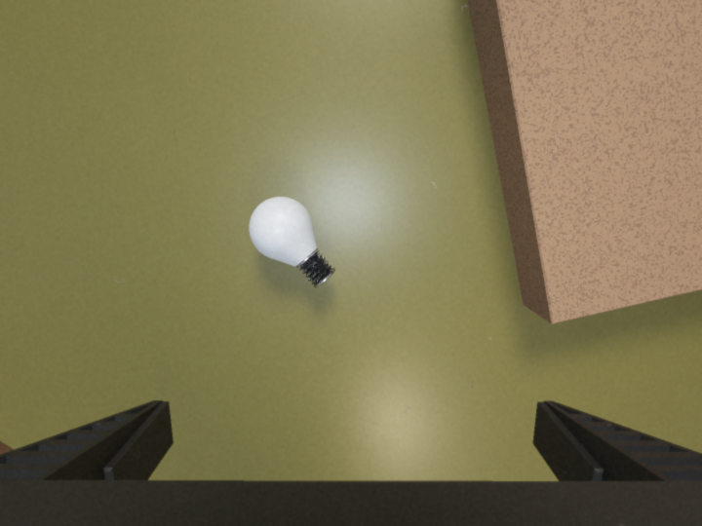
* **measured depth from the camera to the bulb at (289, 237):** 200 millimeters
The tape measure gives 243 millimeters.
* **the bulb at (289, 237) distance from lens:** 243 millimeters
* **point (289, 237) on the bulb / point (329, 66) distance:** 124 millimeters
